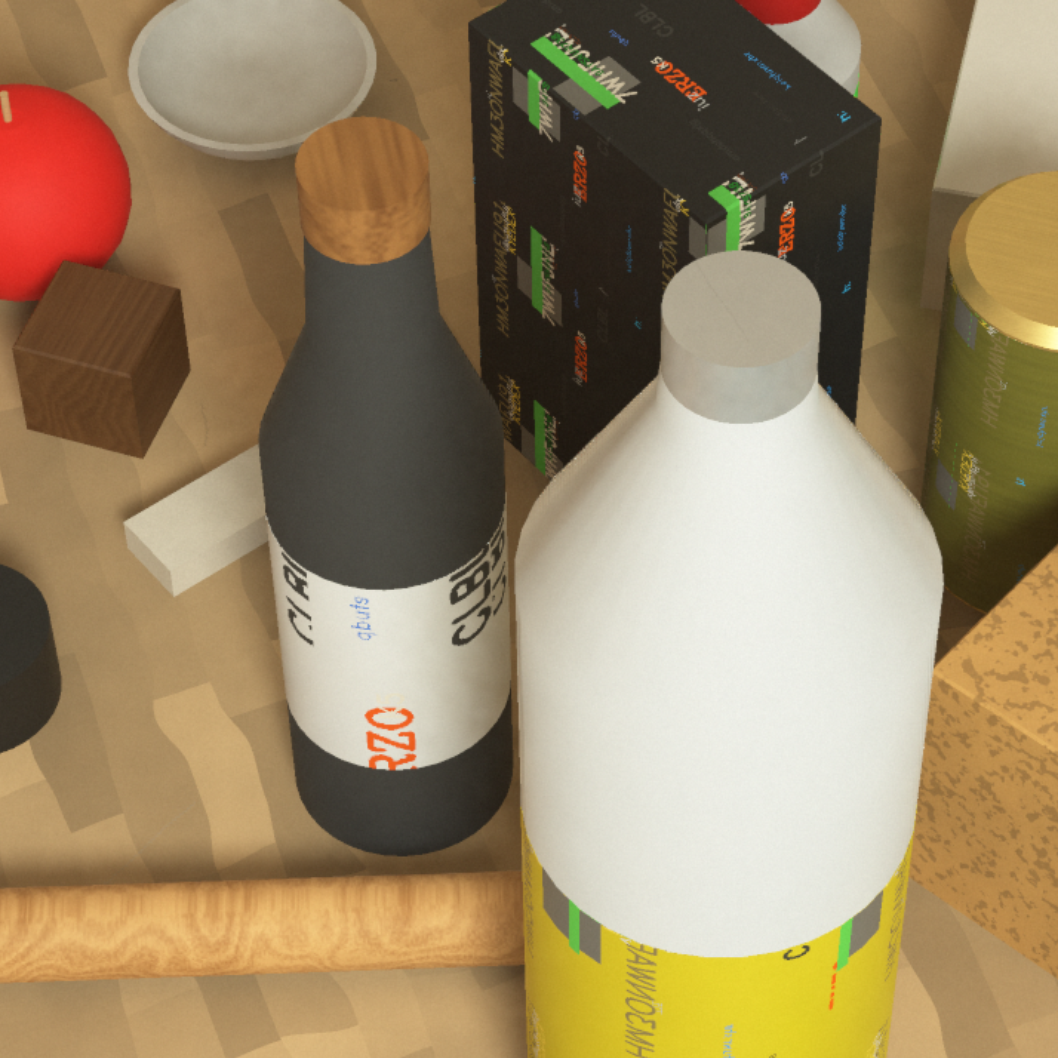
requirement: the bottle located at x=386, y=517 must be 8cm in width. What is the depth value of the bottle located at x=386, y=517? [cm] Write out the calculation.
Real size ≈ 5.8 cm
Edge pixels: (265, 491), (504, 481)
Size in the image = √((504 - 265)² + (491 - 481)²) = 239 px
Focal length ≈ 3650 px
Depth = focal length · real size / size in the image = 3650 · 5.8 / 239 = 88.6 cm
